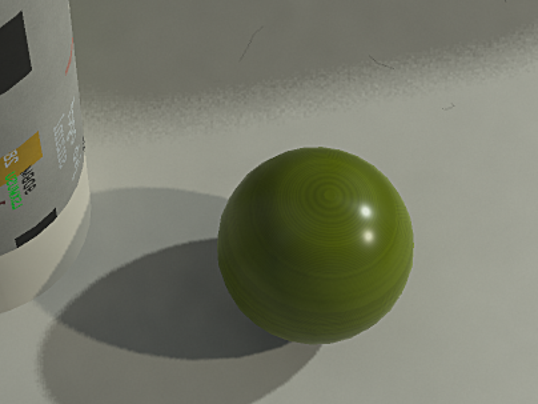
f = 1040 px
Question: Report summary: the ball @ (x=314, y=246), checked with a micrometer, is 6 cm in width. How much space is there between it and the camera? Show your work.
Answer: Actual size = 6.0 cm (your figure)
Edges: (227, 289), (402, 202)
Size in the image = √((402 − 227)² + (289 − 202)²) = 195 px
Distance = focal length × actual size ÷ size in the image = 1040 × 6.0 ÷ 195 = 32.0 cm
